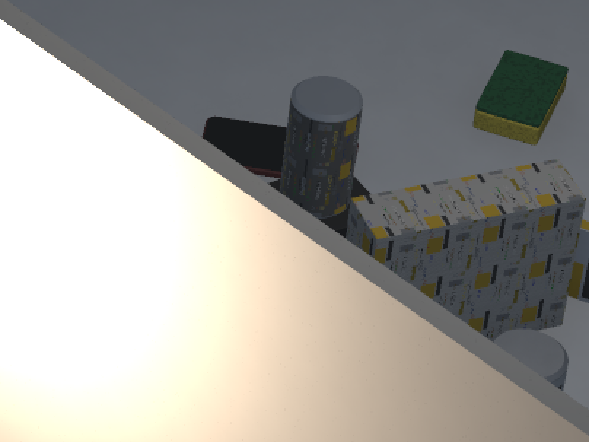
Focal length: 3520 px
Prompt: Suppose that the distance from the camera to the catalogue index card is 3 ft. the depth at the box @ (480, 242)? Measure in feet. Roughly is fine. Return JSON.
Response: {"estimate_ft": 11}

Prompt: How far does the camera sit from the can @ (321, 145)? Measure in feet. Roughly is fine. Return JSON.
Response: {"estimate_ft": 11}

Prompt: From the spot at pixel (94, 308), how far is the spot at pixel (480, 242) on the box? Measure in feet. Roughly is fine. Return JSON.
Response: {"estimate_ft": 2}

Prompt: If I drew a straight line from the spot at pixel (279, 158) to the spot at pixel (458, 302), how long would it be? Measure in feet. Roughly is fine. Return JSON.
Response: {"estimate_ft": 1}

